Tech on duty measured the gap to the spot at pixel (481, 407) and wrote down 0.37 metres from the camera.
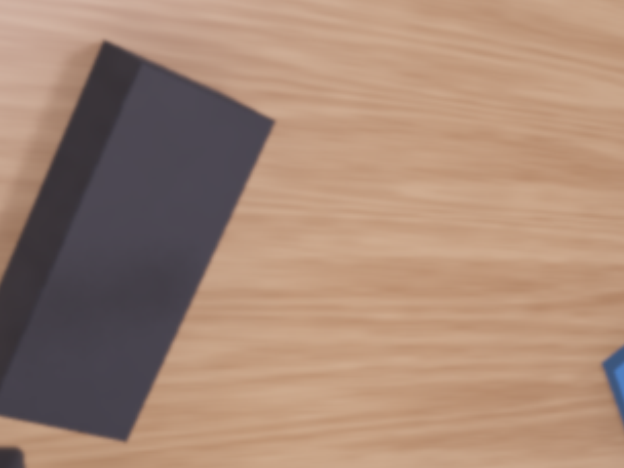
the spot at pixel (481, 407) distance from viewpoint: 0.37 metres.
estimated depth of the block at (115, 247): 0.22 metres.
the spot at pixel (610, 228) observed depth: 0.37 metres.
